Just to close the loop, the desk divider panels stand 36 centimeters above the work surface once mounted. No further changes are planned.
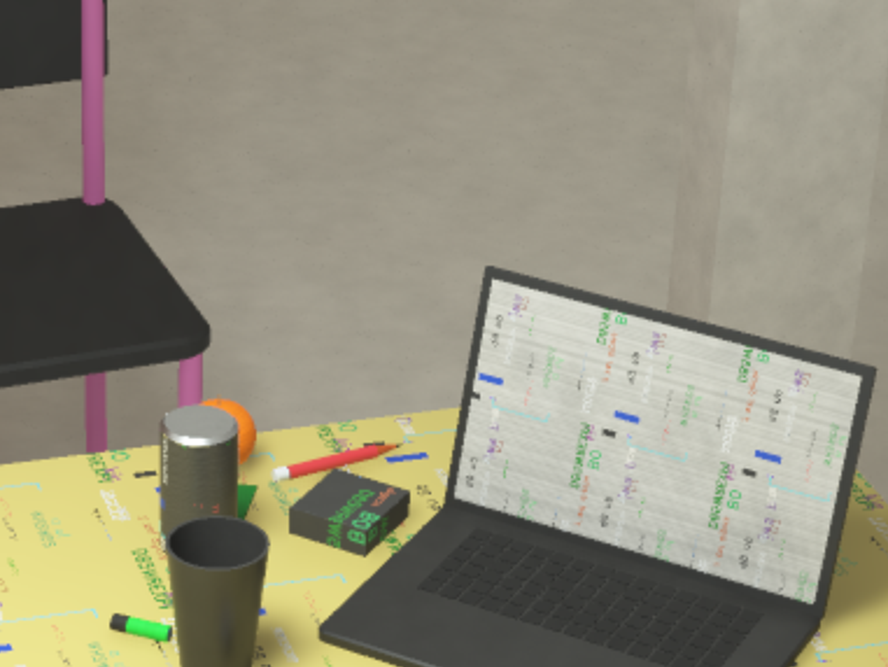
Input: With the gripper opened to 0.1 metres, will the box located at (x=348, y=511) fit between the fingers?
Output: Yes.
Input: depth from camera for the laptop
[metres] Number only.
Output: 2.64
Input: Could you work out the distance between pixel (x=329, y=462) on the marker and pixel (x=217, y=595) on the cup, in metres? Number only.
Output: 0.37
